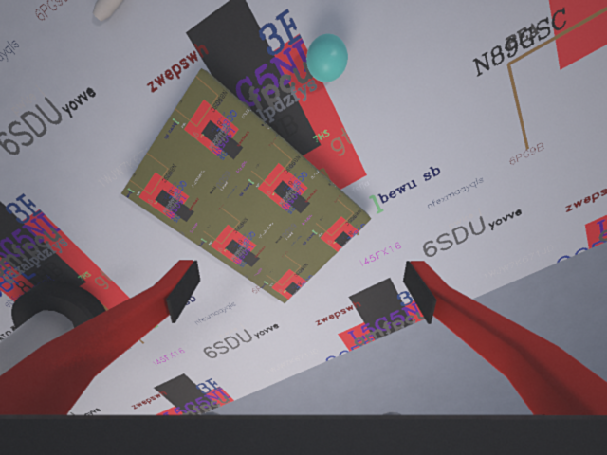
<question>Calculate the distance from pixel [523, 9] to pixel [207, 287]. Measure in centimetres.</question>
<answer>38.3</answer>
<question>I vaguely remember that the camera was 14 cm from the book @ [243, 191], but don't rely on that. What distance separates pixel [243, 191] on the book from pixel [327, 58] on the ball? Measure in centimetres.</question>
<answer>12.8</answer>
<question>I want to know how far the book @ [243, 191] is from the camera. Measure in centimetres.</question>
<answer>25</answer>
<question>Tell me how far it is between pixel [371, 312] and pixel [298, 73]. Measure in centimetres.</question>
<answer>26.7</answer>
